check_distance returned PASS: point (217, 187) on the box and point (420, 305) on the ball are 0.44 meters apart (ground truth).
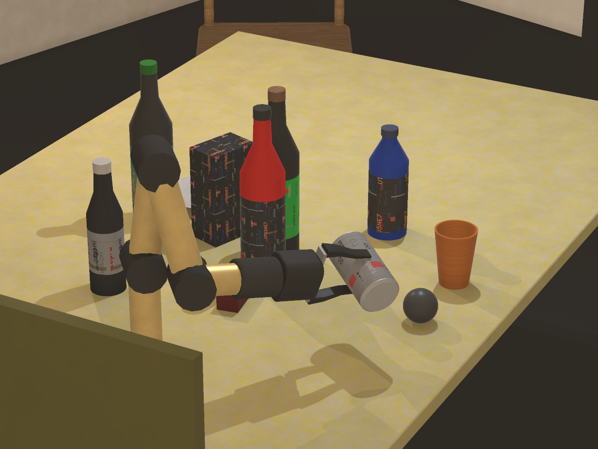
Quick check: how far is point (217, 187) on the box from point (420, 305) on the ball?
0.44 meters

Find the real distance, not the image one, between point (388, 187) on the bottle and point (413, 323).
0.31 meters

